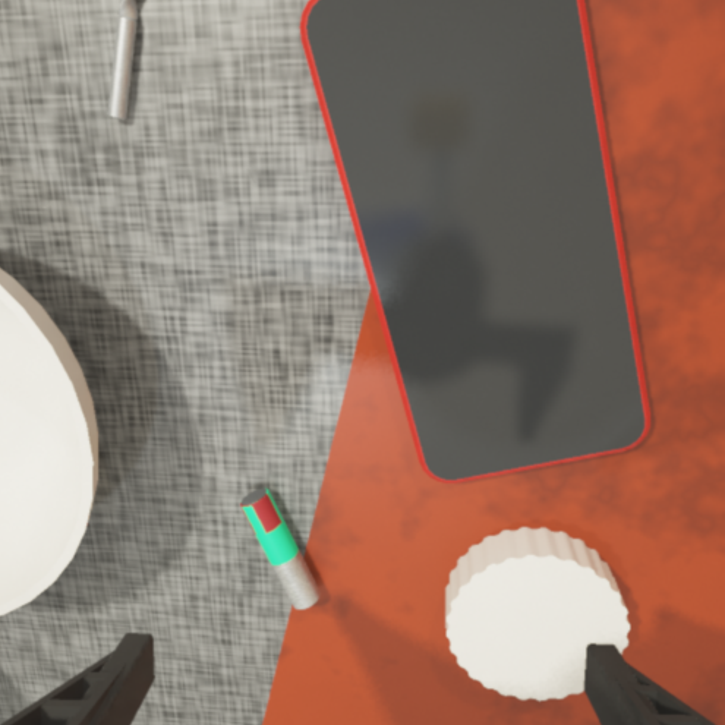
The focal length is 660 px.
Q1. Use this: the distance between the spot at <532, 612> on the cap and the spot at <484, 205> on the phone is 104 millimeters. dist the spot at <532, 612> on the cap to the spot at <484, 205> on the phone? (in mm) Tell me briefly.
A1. Using the given value, 104 millimeters.

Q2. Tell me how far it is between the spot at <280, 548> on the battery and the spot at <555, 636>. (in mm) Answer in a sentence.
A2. It comes to 76 millimeters.

